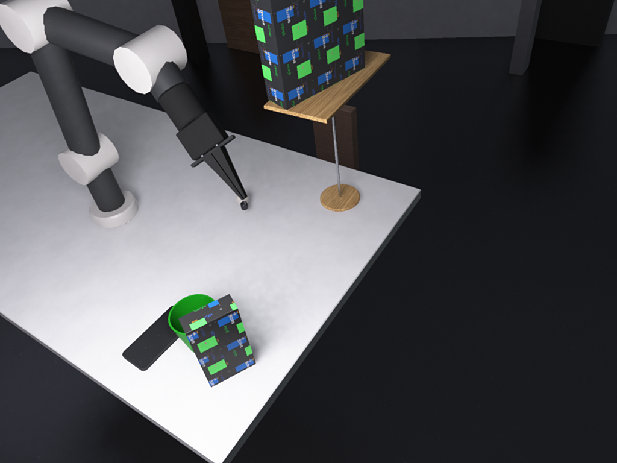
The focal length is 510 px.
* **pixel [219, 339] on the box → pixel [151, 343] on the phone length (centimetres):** 21.3
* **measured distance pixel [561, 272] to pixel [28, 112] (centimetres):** 212.6
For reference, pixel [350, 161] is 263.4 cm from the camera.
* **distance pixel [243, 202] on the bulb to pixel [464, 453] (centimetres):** 111.5
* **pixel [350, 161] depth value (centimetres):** 263.4
